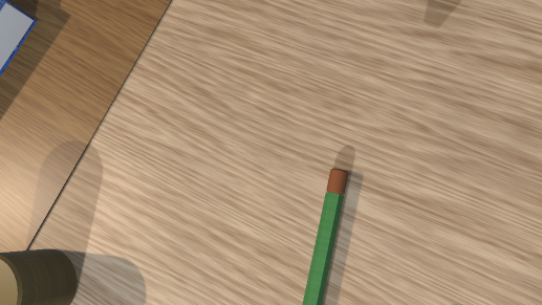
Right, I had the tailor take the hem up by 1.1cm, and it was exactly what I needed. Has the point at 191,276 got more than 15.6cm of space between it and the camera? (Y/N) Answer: Y
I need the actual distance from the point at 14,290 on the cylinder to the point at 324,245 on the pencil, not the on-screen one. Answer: 16cm
